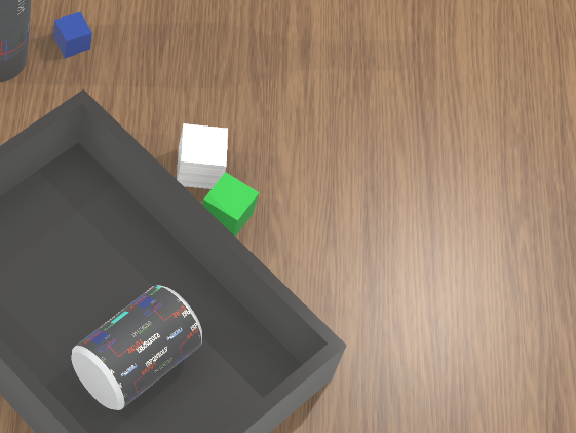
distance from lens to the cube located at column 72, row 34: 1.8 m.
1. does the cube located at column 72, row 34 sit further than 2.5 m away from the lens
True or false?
False
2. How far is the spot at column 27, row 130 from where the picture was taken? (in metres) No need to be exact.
1.7
